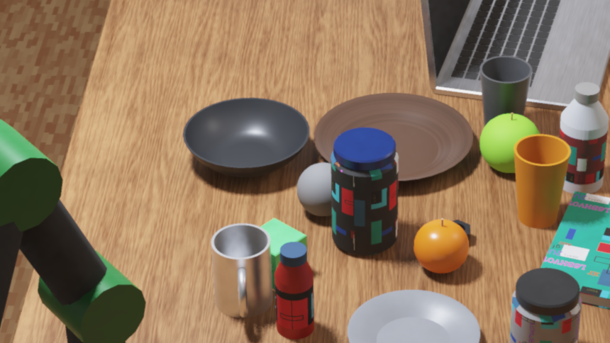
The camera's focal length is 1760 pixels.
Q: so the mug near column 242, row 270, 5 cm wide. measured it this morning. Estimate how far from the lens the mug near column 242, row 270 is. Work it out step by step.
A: Physical size ≈ 5.0 cm (given)
Edges: (213, 271), (271, 269)
Size in pixels = √((271 - 213)² + (271 - 269)²) = 58 px
Depth = focal length × physical size / size in pixels = 1760 × 5.0 / 58 = 151.7 cm
